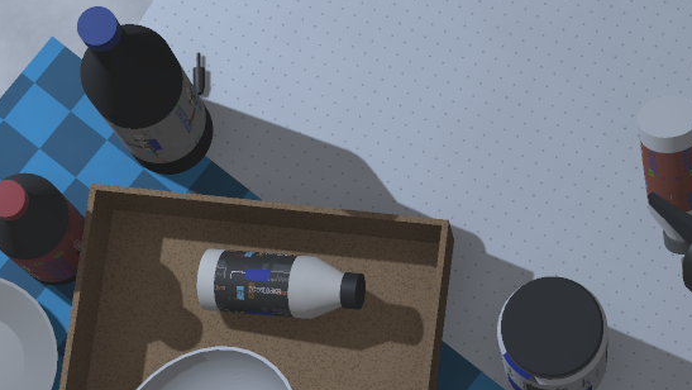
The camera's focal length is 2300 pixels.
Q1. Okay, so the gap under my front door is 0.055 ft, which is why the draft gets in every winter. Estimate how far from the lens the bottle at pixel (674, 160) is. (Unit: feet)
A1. About 5.5 ft

